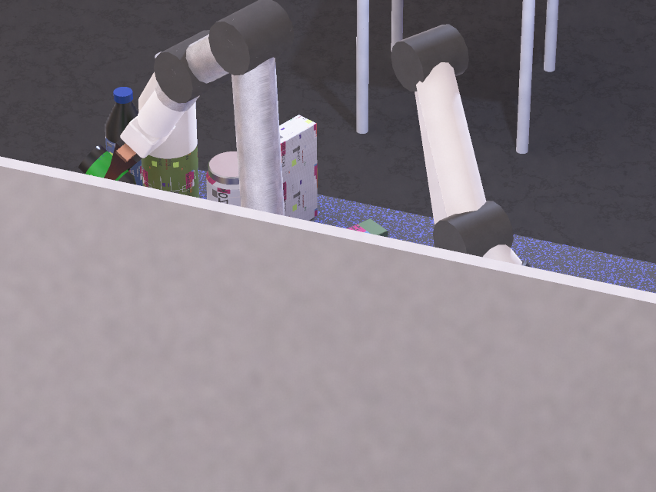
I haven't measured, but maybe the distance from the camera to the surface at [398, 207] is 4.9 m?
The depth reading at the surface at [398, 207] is 5.8 m.
